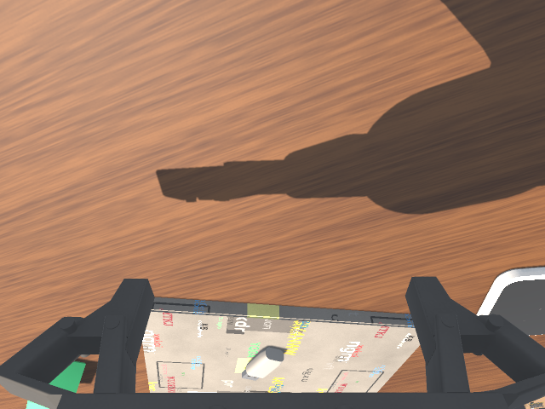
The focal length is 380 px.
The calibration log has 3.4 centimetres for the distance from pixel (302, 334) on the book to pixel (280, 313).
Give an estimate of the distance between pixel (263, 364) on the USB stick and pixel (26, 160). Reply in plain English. The Euclidean distance from pixel (263, 364) on the USB stick to pixel (26, 160) measures 25 centimetres.
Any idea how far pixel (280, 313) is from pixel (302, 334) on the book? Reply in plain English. From pixel (302, 334) on the book to pixel (280, 313) it is 3.4 centimetres.
